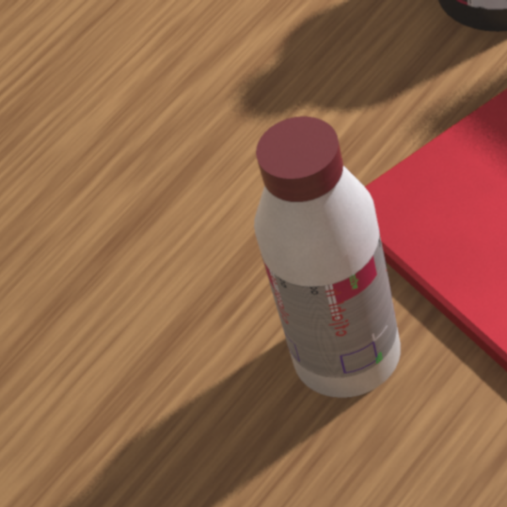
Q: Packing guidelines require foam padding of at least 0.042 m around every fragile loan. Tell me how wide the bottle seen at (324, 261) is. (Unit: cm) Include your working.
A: Depth ~ 56.4 cm
Opposite edges: (266, 268), (381, 245)
Apparent size = sqrt((381 - 266)**2 + (268 - 245)**2) = 117 px
Focal length ~ 1480 px
Actual size = depth * apparent size / focal length = 56.4 * 117 / 1480 = 4.5 cm
